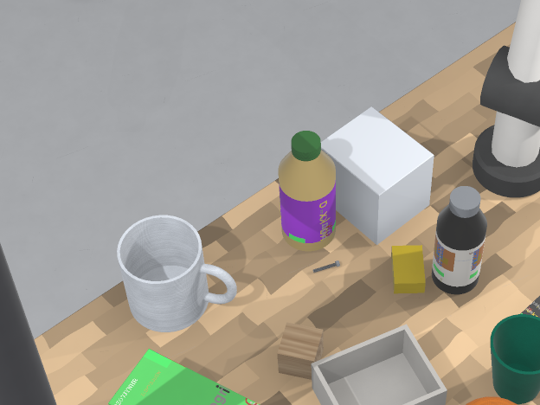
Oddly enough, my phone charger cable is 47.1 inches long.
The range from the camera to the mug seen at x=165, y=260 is 52 inches.
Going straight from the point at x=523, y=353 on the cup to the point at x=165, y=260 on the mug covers 15.3 inches.
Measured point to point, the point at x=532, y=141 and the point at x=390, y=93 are 47.8 inches apart.
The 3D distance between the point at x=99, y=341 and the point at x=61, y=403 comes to 3.1 inches.
